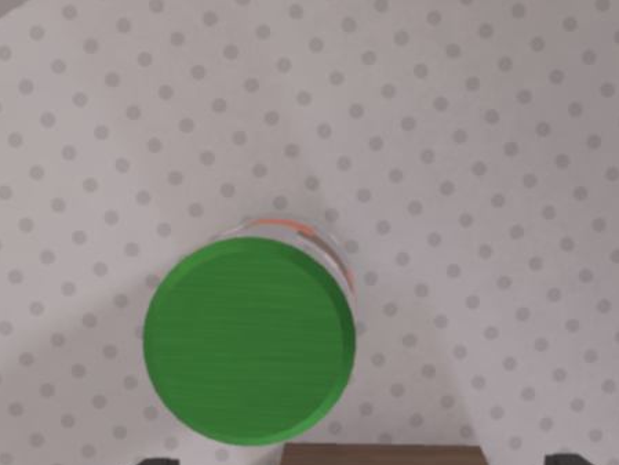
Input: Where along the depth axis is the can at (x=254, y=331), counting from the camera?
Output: ~26.4cm.
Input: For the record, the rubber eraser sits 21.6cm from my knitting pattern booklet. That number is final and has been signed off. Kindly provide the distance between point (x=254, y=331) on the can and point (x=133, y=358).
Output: ~14.4cm.
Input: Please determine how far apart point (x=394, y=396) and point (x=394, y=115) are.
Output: ~12.7cm.
